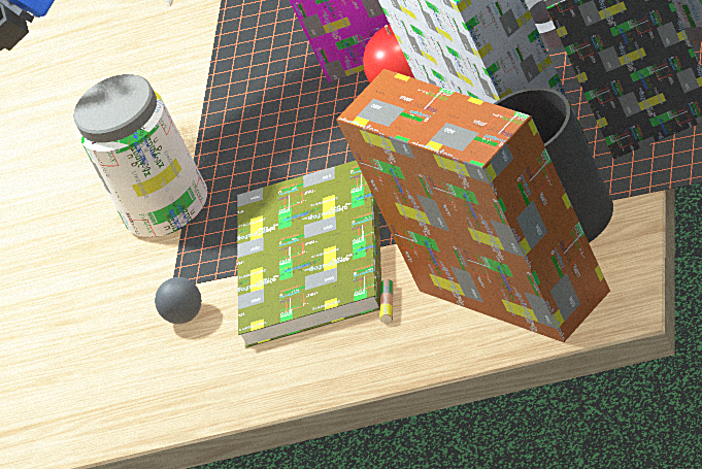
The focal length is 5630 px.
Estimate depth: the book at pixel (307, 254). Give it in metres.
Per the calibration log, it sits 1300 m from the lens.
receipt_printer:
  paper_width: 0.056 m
Roughly 4.75 m. The 1300 m figure must have the wrong number or unit.
